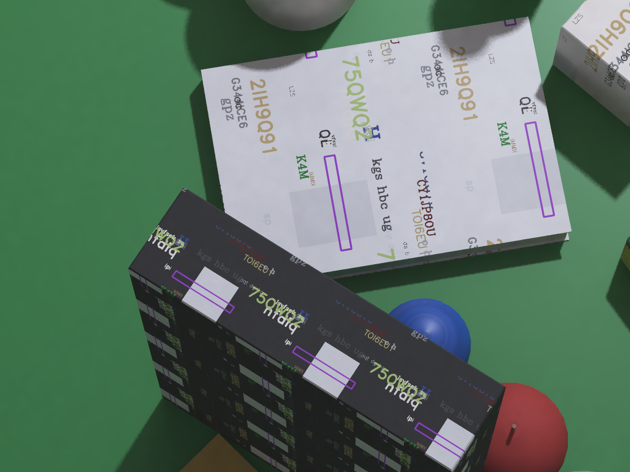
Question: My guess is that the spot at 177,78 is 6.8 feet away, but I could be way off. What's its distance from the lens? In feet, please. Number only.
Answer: 5.9

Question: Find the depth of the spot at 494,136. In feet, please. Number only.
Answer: 5.8

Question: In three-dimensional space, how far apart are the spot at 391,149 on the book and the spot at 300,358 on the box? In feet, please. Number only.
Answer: 1.2

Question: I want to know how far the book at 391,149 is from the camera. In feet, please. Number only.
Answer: 5.8

